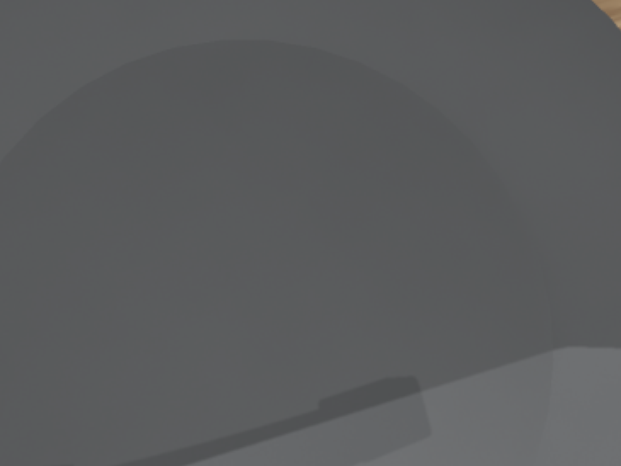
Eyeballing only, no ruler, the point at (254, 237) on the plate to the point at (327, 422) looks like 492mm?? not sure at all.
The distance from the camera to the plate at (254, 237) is 182mm.
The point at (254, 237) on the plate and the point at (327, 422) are 43mm apart.
